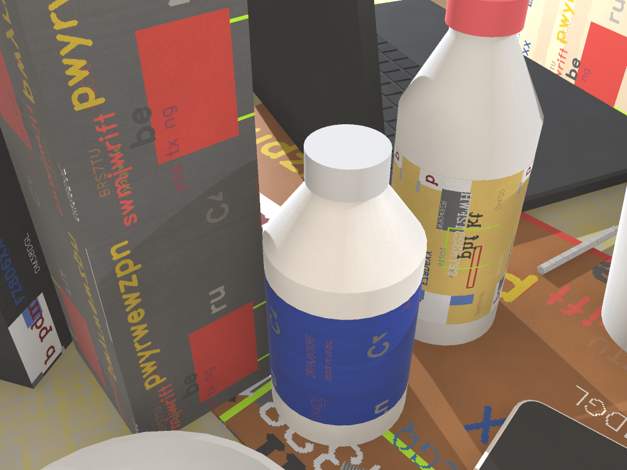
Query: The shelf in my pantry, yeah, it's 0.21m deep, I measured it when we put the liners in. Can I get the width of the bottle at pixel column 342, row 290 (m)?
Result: 0.058m
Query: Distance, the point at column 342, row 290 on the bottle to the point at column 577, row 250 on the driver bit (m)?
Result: 0.206m
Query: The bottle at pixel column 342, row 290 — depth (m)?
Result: 0.219m
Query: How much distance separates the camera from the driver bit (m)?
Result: 0.369m
